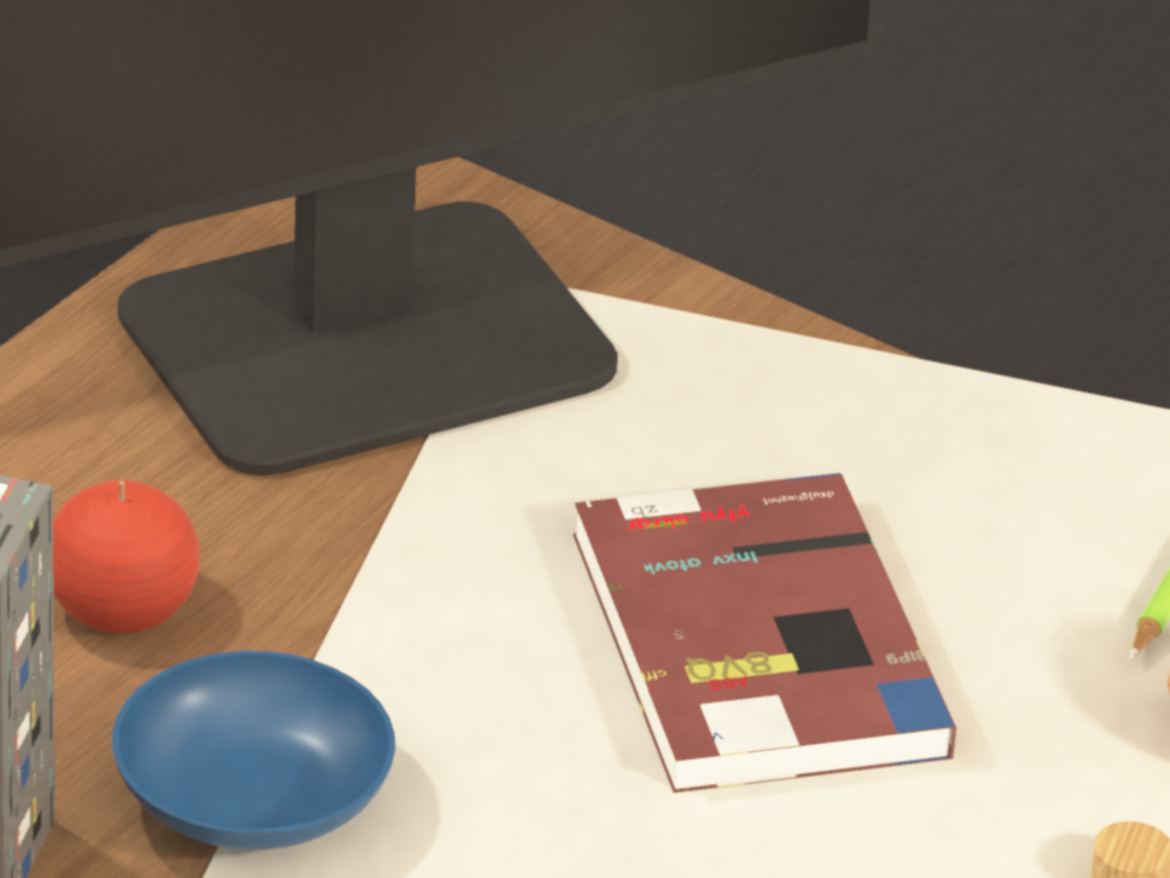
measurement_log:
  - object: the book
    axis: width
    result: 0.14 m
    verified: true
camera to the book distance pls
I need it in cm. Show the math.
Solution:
Physical size = 14.0 cm (your figure)
Opposite edges: (616, 648), (904, 613)
Size in the image = sqrt((904 - 616)^2 + (648 - 613)^2) = 290 px
Focal length: about 6200 px
Distance from the camera = focal length * physical size / size in the image = 6200 * 14.0 / 290 = 299.3 cm
